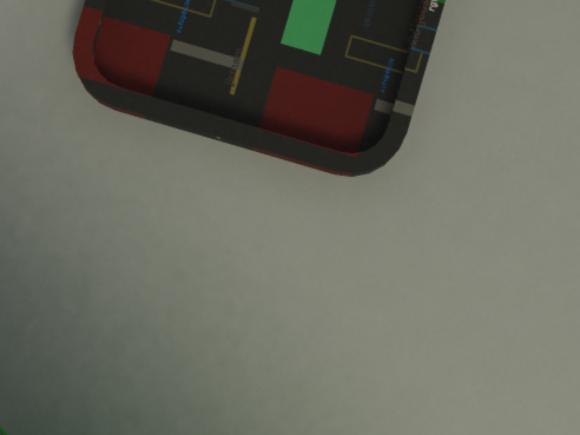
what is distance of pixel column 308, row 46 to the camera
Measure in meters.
Approximately 1.097 m

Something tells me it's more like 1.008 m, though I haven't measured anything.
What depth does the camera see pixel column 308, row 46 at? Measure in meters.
Approximately 1.097 m

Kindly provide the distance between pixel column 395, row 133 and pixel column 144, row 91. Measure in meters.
Approximately 0.091 m

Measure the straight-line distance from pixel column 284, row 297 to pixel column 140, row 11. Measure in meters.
Approximately 0.114 m

